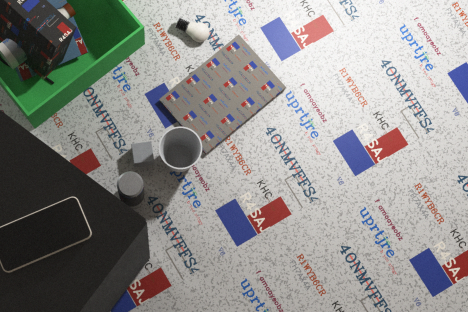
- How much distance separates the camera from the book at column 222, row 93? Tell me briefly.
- Estimated at 2.15 metres.
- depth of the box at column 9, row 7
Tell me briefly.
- Close to 1.96 metres.
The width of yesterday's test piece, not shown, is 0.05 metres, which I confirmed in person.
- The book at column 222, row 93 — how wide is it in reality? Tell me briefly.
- roughly 0.15 metres
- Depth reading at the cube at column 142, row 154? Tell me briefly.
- Roughly 2.1 metres from the viewpoint.
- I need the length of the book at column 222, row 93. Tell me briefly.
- About 0.22 metres.
